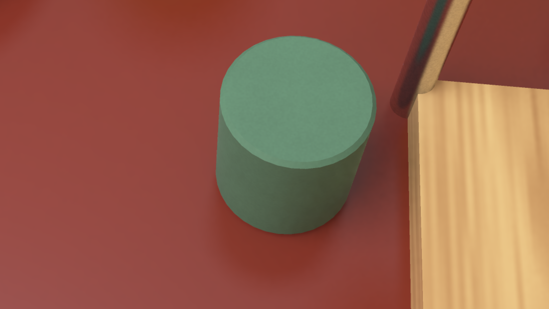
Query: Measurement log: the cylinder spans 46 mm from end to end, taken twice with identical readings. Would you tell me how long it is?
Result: According to the information above, 46 mm.
